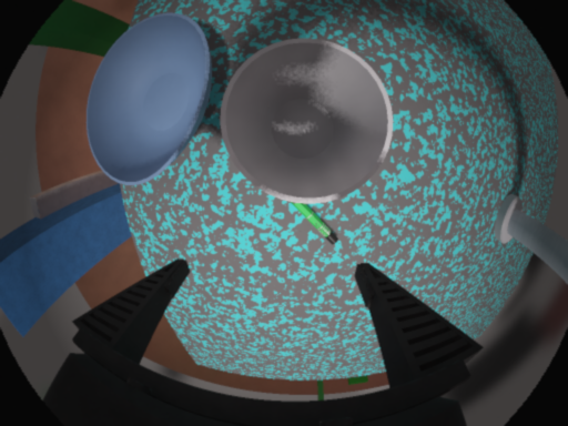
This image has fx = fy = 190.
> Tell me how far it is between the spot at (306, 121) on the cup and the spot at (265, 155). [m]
around 0.062 m
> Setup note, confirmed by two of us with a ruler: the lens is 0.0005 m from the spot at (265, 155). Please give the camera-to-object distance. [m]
That 0.0005 m doesn't fit this picture. I'd estimate 0.129 m.
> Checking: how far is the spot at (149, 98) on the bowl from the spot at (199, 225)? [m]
around 0.166 m
